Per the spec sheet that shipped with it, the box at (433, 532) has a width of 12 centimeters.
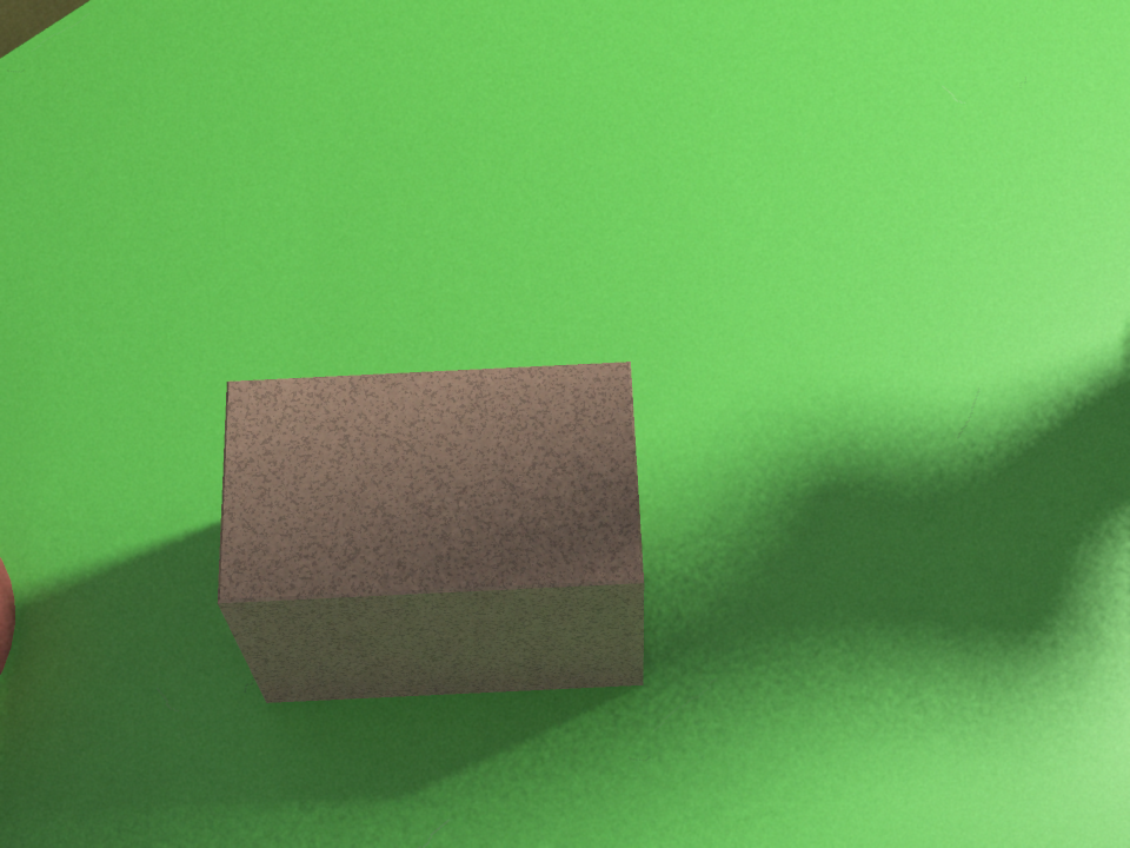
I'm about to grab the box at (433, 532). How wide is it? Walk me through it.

Physical span ≈ 12.0 cm, as given
Answer: 12.0 cm
